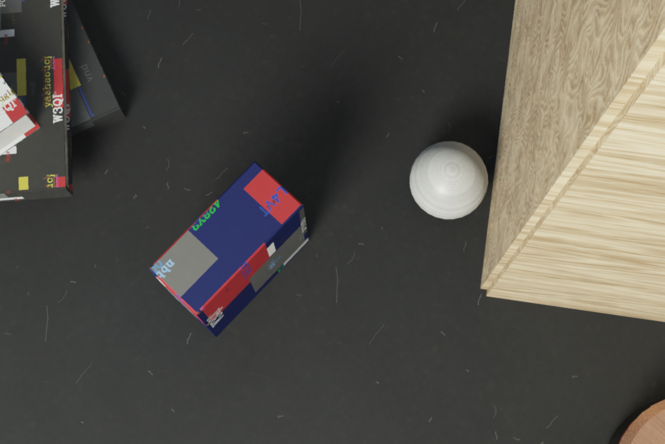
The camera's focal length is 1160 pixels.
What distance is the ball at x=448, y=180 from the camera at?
0.572 meters.

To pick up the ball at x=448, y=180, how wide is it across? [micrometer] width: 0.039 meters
0.039 meters.

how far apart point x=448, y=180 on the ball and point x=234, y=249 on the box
0.119 meters.

